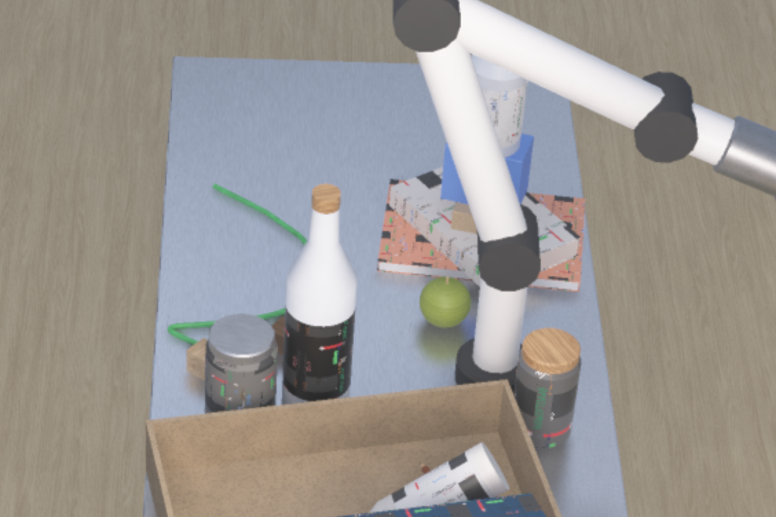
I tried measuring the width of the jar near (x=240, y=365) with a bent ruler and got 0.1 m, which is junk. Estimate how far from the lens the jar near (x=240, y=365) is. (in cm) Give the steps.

Physical size ≈ 7.7 cm
Edges: (205, 363), (277, 363)
Size in pixels = 277 - 205 = 72 px
Focal length ≈ 2490 px
Distance from the camera = focal length * physical size / size in pixels = 2490 * 7.7 / 72 = 266.3 cm
